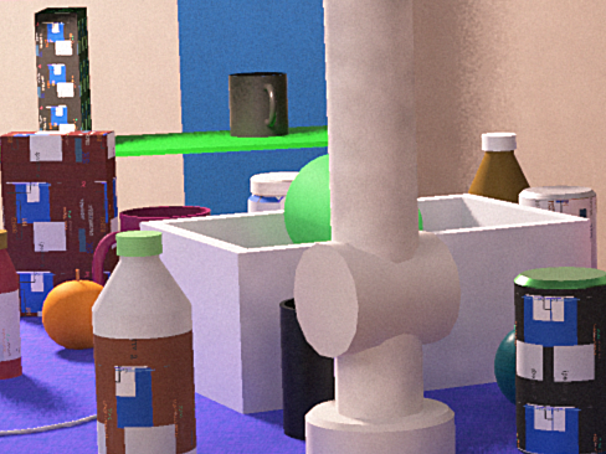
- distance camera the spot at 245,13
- 4.4 metres
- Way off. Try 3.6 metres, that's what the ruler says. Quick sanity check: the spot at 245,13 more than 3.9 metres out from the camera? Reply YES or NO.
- NO
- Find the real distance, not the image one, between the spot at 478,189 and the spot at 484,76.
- 2.6 metres
